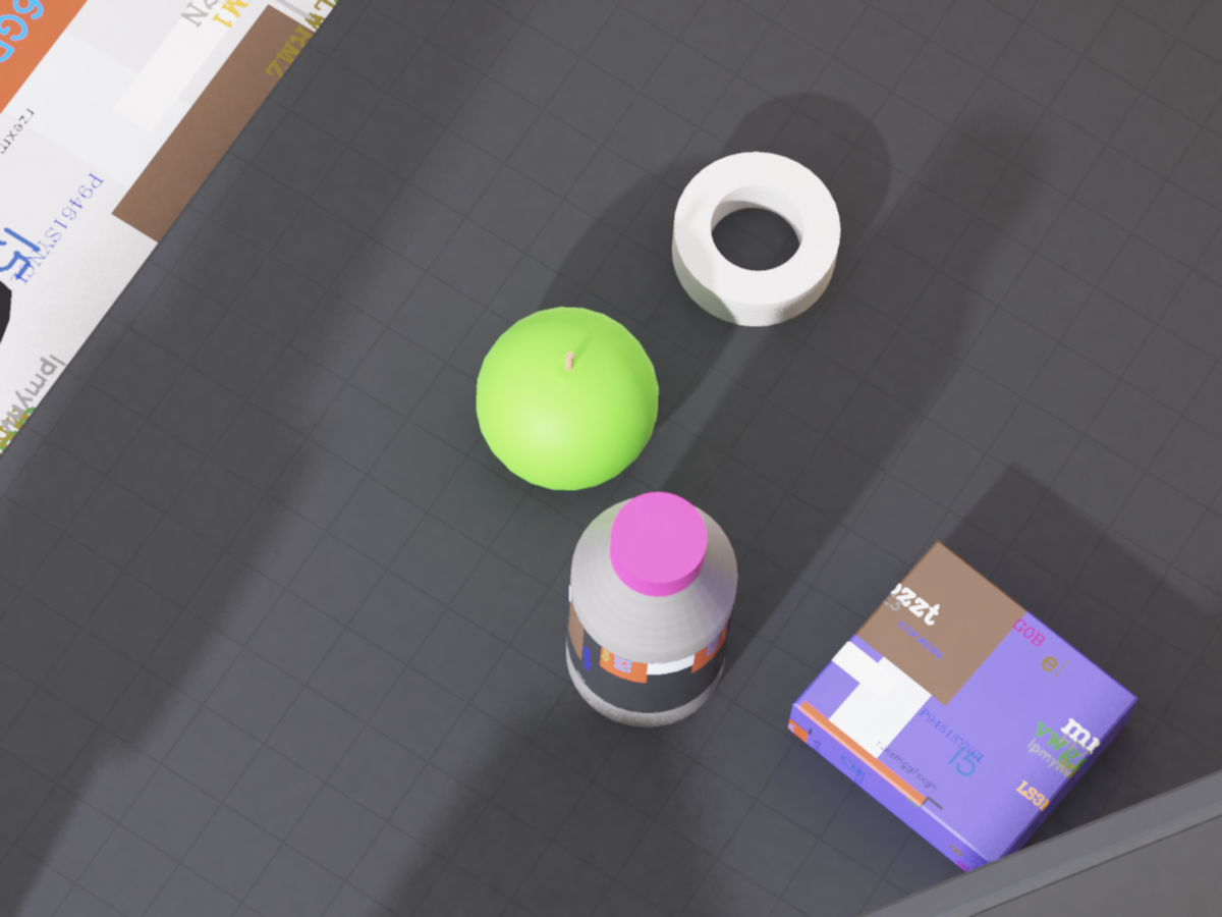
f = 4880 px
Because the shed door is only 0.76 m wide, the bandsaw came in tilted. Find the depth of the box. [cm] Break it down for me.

True size ≈ 8.6 cm
Edges: (859, 629), (1065, 795)
Size in the image = √((1065 − 859)² + (795 − 629)²) = 265 px
Depth = focal length × true size / size in the image = 4880 × 8.6 / 265 = 158.4 cm
